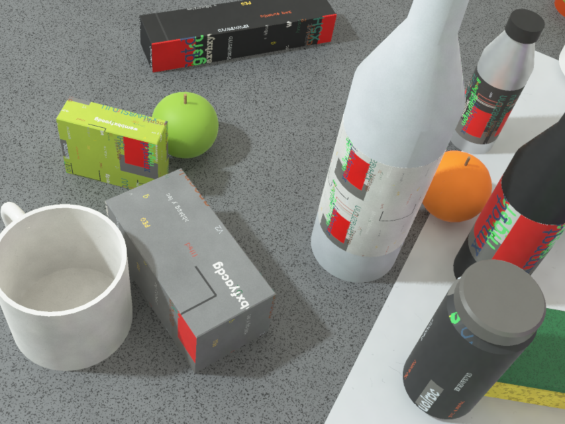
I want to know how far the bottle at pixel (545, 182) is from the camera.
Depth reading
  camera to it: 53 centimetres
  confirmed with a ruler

53 centimetres

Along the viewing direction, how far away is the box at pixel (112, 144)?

64 centimetres

